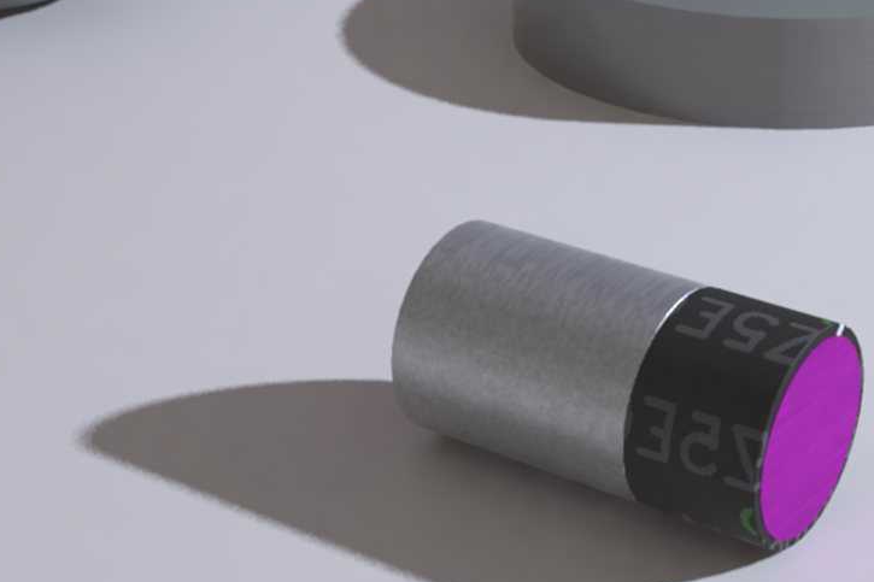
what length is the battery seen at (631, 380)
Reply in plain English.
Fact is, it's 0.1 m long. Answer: No need to estimate: it's 0.1 m.
